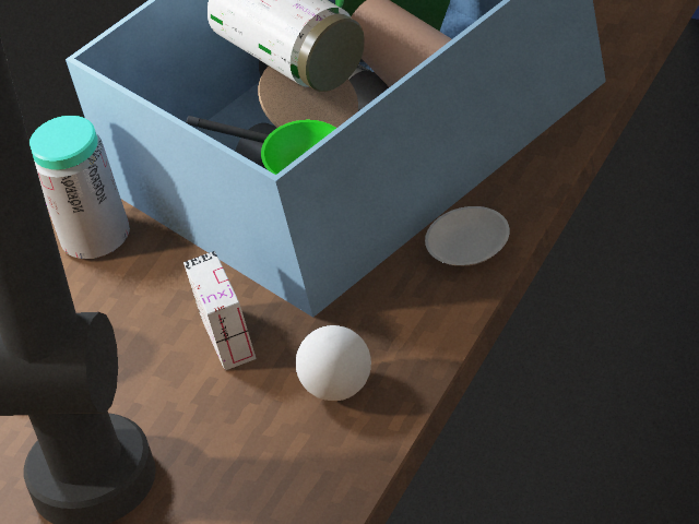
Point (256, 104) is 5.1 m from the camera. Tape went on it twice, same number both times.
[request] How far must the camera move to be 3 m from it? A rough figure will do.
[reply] 2.1 m
